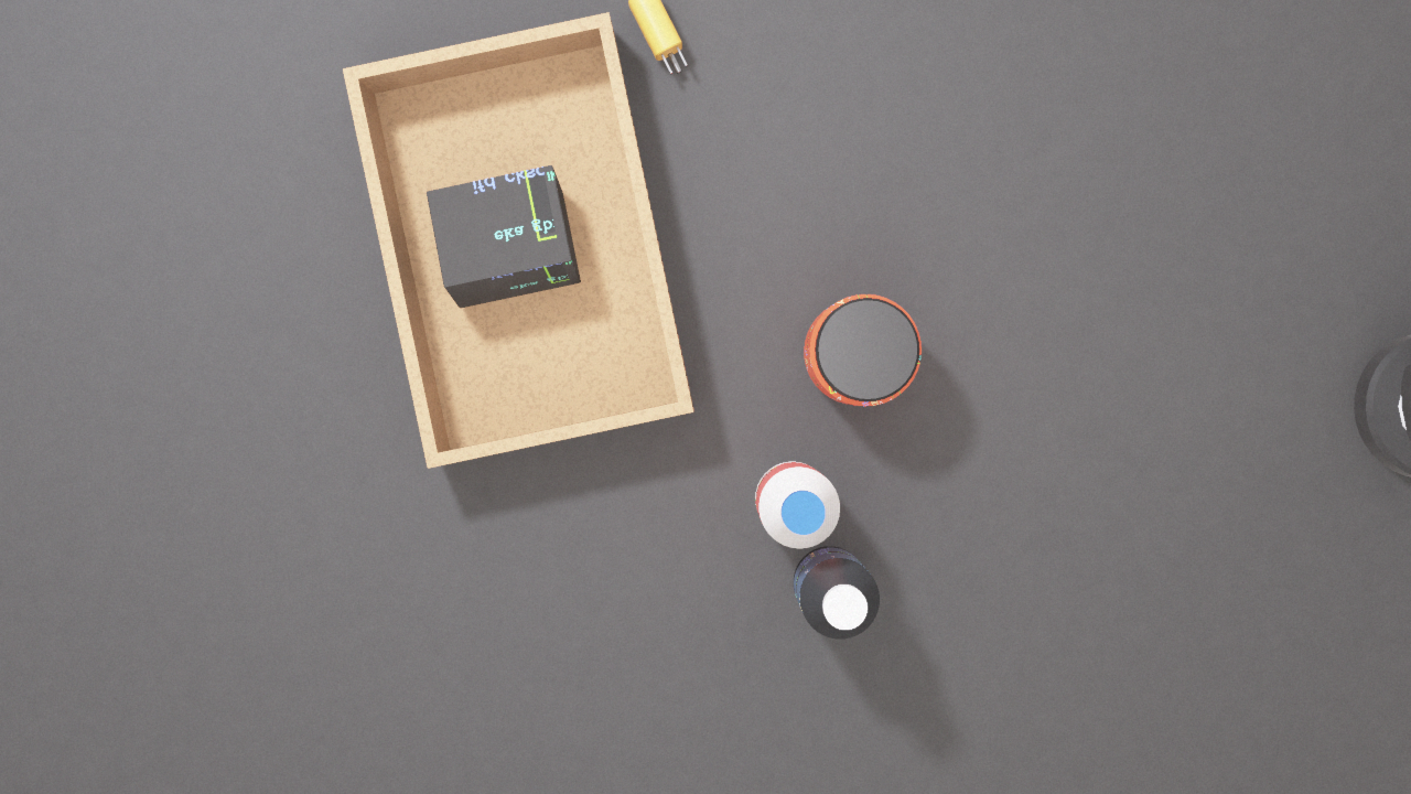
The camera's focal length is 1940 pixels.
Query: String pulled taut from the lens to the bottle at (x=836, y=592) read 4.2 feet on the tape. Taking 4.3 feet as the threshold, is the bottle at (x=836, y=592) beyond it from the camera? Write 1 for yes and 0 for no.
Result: 0
